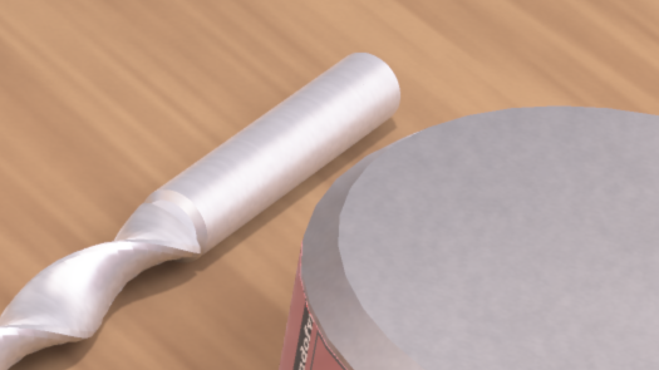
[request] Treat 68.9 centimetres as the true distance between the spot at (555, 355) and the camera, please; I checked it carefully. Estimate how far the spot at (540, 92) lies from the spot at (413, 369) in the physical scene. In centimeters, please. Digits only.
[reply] 17
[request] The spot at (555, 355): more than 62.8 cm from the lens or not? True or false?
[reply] True.
